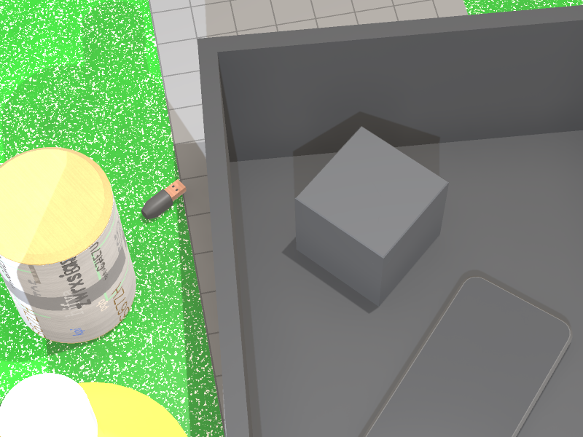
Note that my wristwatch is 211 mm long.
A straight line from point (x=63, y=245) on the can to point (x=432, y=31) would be 240 mm long.
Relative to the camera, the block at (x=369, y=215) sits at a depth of 724 mm.
